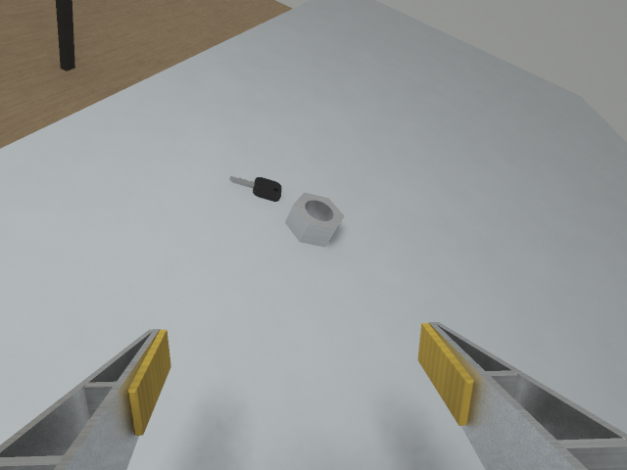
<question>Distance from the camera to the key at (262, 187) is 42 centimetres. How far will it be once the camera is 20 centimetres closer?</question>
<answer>22 centimetres</answer>
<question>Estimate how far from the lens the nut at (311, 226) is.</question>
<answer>37.3 centimetres</answer>
